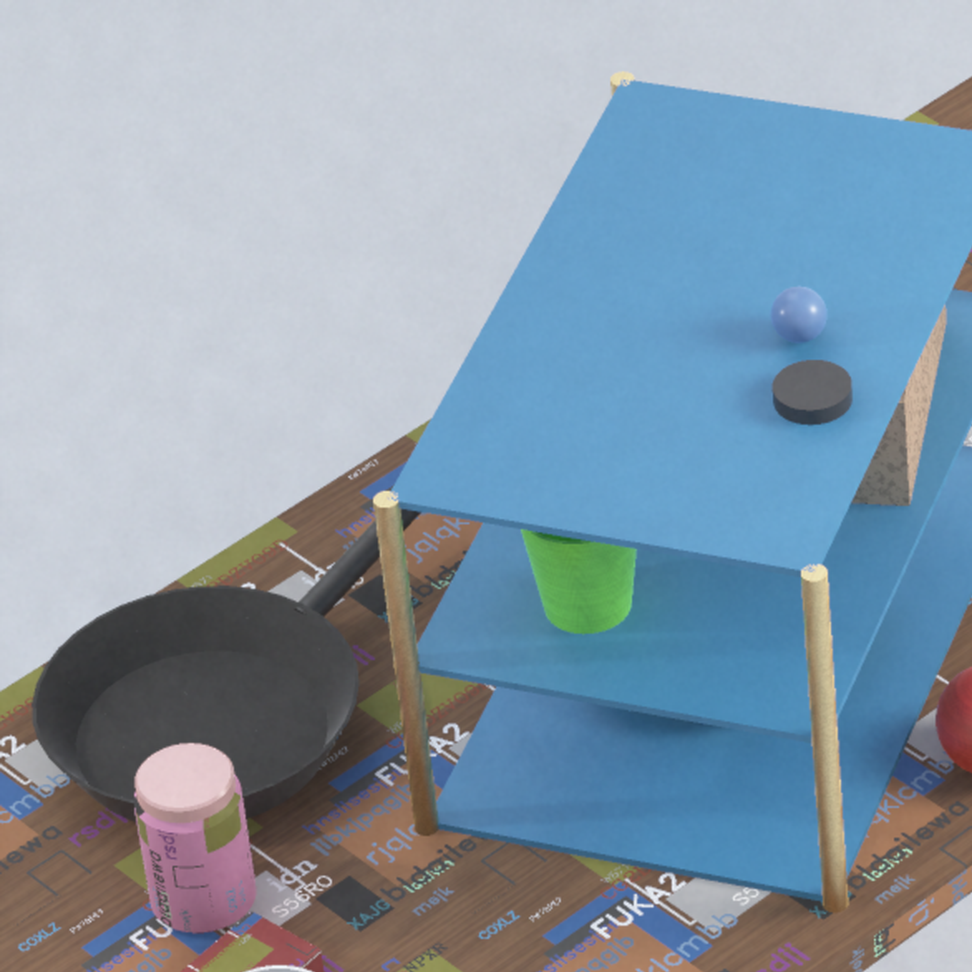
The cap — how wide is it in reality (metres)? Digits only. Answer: 0.05
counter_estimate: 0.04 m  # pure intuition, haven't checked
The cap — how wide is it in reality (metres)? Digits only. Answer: 0.05
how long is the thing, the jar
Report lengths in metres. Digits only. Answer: 0.14
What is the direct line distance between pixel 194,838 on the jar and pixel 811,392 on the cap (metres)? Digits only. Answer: 0.53
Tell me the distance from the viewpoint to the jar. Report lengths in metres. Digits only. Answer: 4.19
